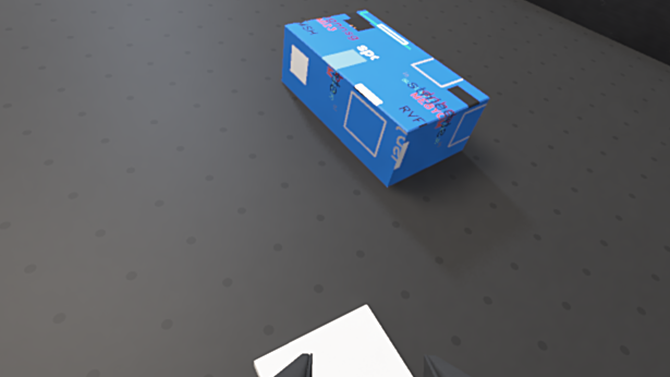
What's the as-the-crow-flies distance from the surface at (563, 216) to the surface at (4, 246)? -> About 34 centimetres.
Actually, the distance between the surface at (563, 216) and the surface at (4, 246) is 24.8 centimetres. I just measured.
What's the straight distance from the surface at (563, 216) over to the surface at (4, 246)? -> 24.8 centimetres.
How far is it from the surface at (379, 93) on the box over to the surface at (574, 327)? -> About 13 centimetres.
